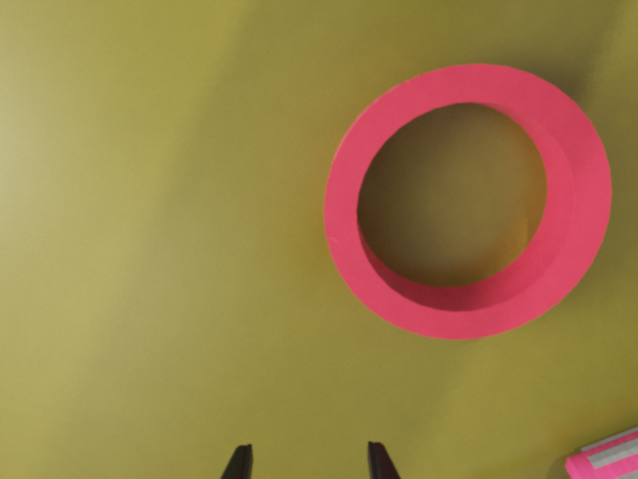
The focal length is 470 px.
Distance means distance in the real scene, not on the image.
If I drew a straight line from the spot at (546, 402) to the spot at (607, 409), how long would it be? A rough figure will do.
3 cm.
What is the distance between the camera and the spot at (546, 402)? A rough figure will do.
21 cm.
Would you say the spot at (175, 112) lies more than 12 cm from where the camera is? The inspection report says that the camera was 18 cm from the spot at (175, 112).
Yes.
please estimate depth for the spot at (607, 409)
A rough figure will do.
20 cm.
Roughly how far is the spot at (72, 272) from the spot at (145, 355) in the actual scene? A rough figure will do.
5 cm.
